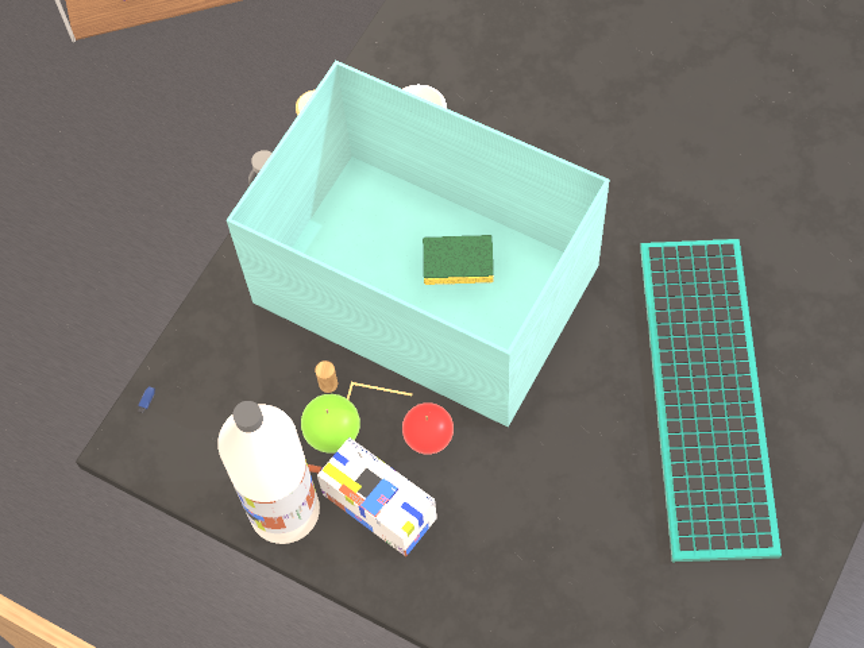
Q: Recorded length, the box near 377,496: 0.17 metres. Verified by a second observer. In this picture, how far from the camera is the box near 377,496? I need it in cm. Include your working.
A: Physical size = 17.0 cm, as given
Edge pixels: (329, 460), (425, 531)
Apparent size = sqrt((425 - 329)**2 + (531 - 460)**2) = 119 px
Focal length ~ 1510 px
Distance from the camera = focal length * physical size / apparent size = 1510 * 17.0 / 119 = 215.7 cm
